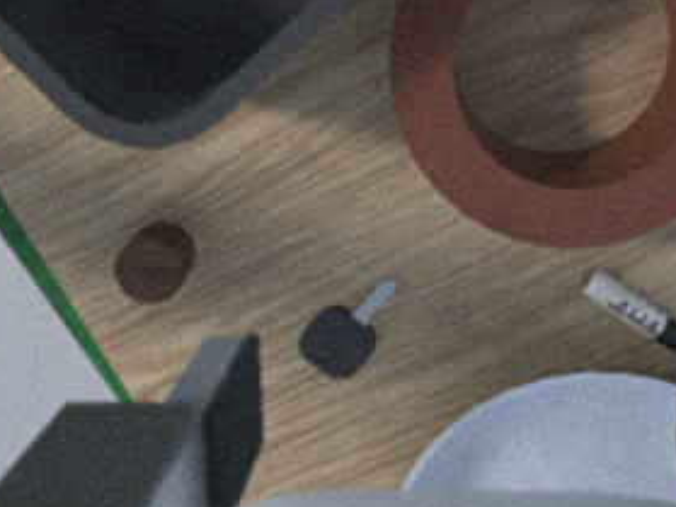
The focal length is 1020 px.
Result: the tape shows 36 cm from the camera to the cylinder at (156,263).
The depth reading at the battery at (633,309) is 36.1 cm.
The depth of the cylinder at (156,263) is 36 cm.
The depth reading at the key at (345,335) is 38.2 cm.
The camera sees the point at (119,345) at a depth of 39.5 cm.
